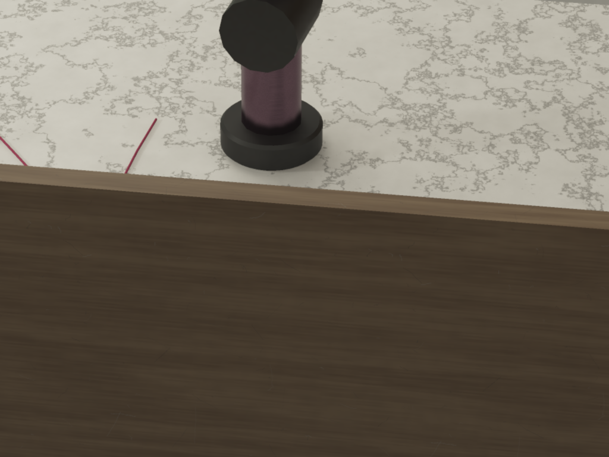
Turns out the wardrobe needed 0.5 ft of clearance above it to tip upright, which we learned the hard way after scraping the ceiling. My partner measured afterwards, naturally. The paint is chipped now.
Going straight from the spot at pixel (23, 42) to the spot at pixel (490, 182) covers 2.2 ft.
